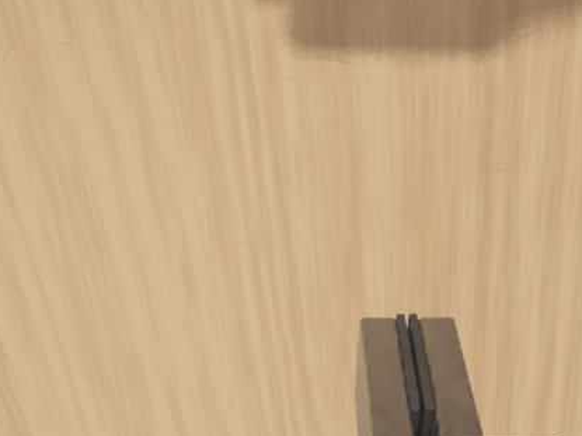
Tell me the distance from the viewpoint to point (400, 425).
12.2 centimeters or so.

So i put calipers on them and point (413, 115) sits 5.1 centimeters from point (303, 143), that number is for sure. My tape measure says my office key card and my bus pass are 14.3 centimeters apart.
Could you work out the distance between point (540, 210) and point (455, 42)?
I get 9.8 centimeters.

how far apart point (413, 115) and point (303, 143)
5.1 centimeters

